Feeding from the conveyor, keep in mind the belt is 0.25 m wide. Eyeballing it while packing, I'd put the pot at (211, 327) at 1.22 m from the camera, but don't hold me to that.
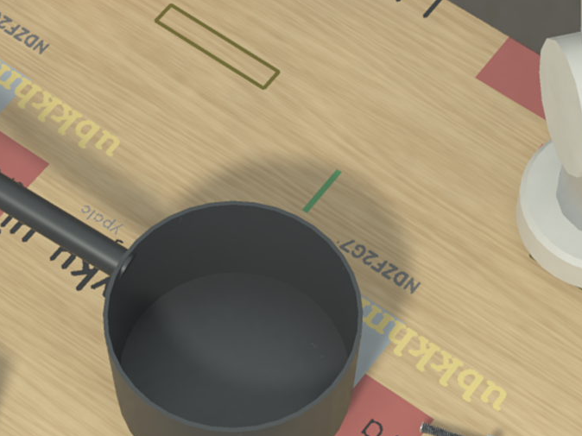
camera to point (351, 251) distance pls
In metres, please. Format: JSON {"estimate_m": 1.51}
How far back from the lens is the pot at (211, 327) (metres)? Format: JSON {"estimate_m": 1.47}
